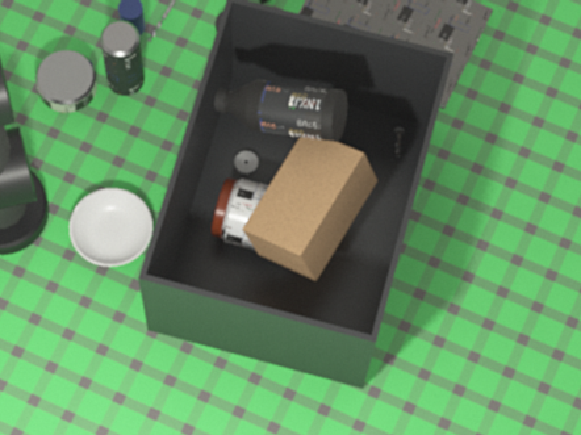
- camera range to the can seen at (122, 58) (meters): 2.23
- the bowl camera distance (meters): 2.28
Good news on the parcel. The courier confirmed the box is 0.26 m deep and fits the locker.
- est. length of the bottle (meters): 0.17
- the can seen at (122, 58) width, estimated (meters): 0.05
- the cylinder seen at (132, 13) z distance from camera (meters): 2.32
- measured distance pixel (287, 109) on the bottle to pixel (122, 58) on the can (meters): 0.27
